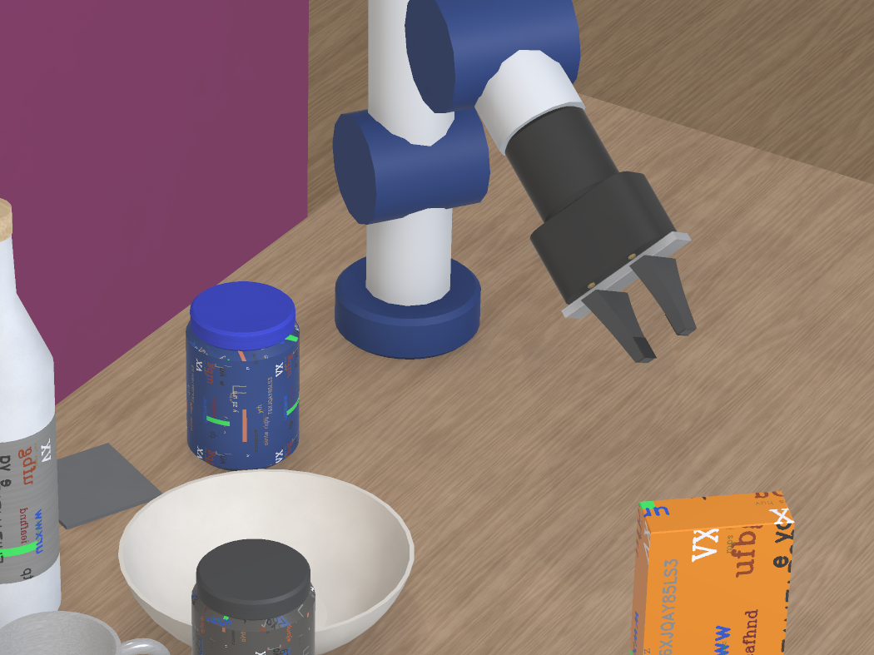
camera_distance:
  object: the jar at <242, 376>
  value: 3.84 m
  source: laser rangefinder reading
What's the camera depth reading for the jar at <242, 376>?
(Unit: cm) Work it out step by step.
Distance from the camera = 384.0 cm (from the question)
So the depth is 384.0 cm.
